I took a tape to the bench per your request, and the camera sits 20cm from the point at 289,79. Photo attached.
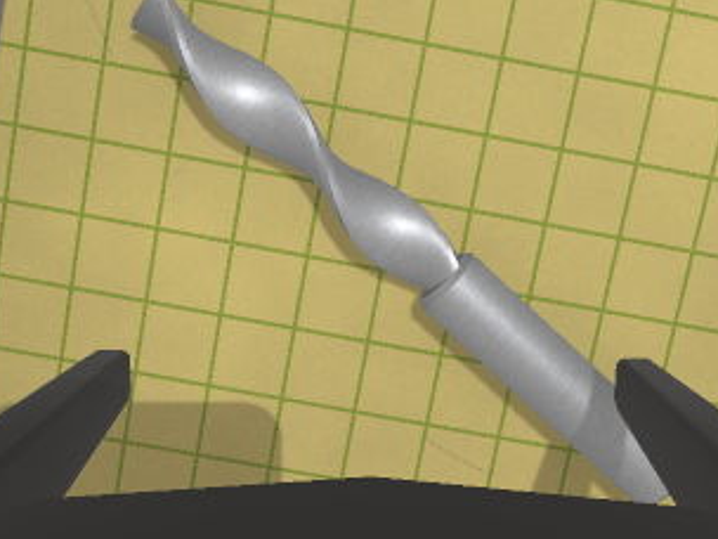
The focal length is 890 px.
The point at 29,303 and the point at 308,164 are 8cm apart.
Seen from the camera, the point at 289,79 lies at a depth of 20cm.
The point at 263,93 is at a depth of 19cm.
